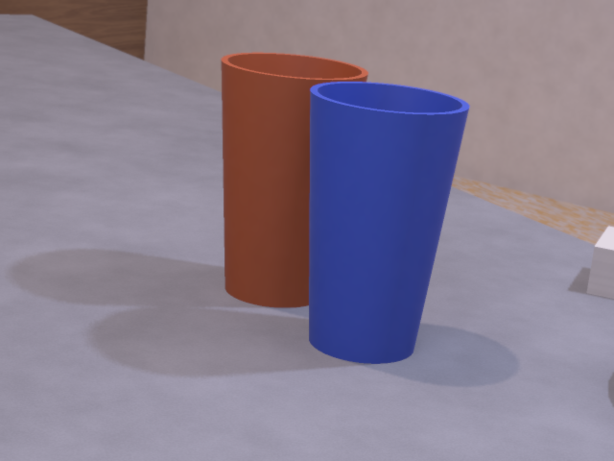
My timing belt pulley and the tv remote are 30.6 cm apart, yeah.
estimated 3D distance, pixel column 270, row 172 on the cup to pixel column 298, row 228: 3 cm
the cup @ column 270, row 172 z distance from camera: 56.5 cm
